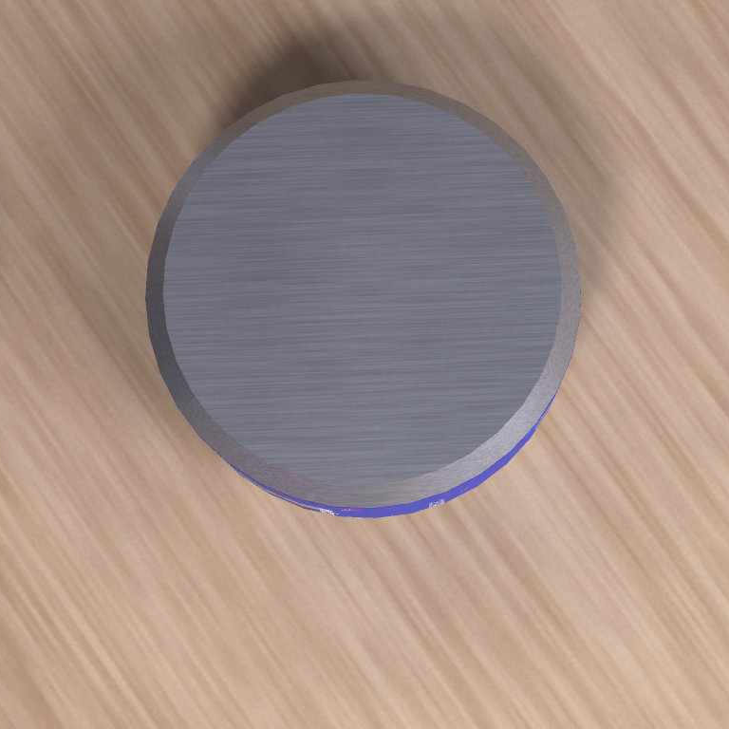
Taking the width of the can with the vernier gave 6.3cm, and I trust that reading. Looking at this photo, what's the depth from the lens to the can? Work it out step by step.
Real size: about 6.3 cm, as given
Opposite edges: (206, 147), (524, 444)
Apparent size = sqrt((524 - 206)^2 + (444 - 147)^2) = 435 px
Focal length: about 1880 px
Distance = focal length * real size / apparent size = 1880 * 6.3 / 435 = 27.2 cm
